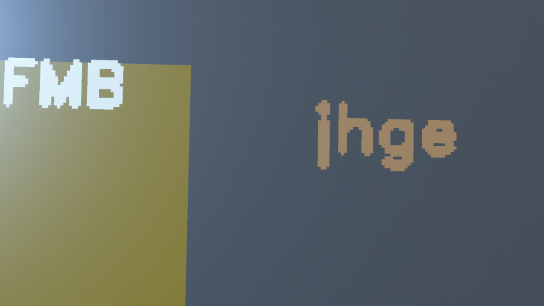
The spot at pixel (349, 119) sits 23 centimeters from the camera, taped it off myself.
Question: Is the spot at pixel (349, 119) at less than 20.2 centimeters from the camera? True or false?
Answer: false

